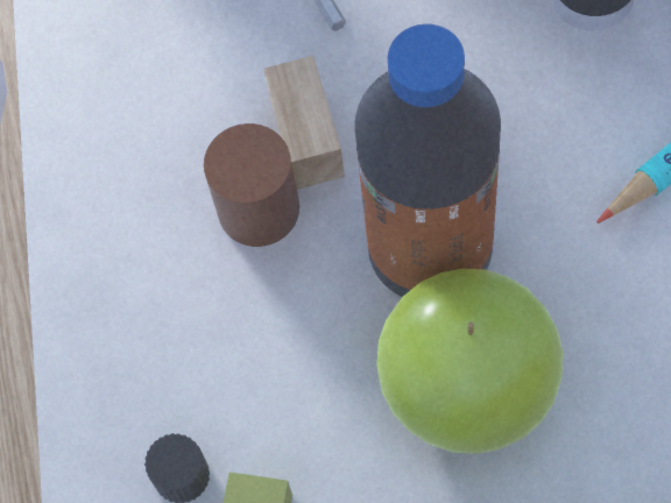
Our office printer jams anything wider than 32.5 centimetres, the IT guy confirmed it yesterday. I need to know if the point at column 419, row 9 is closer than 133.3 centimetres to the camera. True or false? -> True
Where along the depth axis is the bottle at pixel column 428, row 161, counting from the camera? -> Estimated at 69 centimetres.
